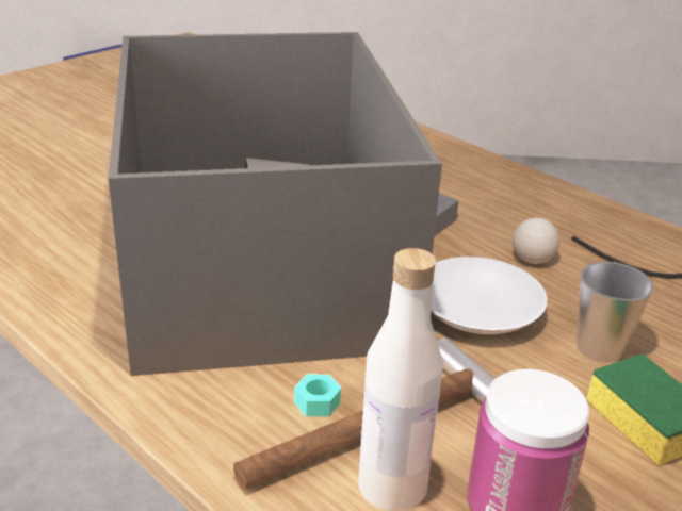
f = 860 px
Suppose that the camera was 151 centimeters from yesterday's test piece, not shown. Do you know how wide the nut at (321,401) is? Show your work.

Depth ≈ 82.0 cm
Opposite edges: (295, 396), (340, 396)
Apparent span = 340 − 295 = 45 px
Actual span = depth × apparent span ÷ focal length = 82.0 × 45 ÷ 860 = 4.3 cm
